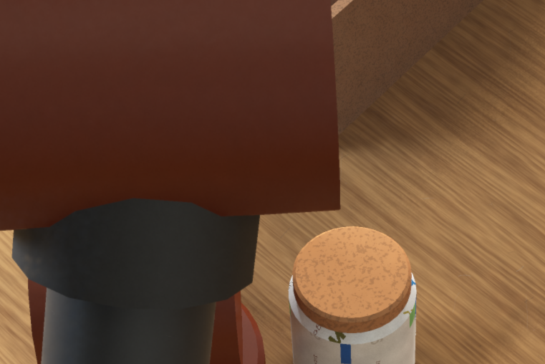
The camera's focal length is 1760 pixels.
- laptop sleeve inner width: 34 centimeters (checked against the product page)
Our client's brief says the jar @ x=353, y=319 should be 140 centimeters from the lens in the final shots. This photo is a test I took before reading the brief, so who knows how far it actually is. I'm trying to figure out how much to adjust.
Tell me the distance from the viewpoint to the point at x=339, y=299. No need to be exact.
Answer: 104 centimeters.
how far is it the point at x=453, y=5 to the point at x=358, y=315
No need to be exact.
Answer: 35 centimeters.
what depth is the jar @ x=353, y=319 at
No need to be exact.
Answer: 103 centimeters.
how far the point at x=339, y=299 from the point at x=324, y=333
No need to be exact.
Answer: 2 centimeters.
